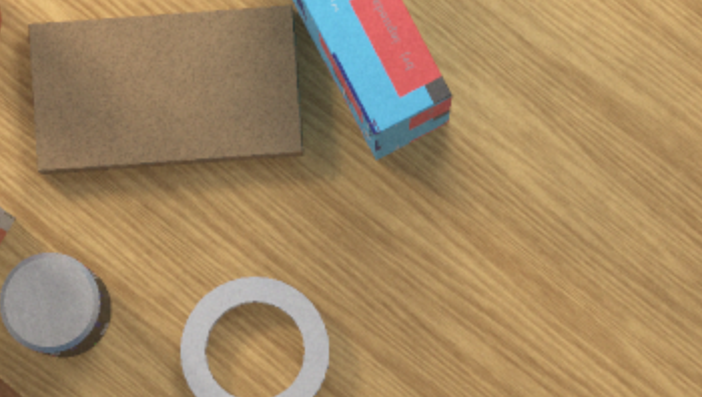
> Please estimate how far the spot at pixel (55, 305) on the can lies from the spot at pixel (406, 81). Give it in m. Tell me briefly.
Approximately 0.31m.
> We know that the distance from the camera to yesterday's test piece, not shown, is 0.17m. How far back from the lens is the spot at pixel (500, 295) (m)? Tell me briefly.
Maybe 2.57m.
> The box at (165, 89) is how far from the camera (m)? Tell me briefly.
2.55m, roughly.
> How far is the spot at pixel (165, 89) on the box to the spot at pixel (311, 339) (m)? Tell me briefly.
Roughly 0.22m in a straight line.
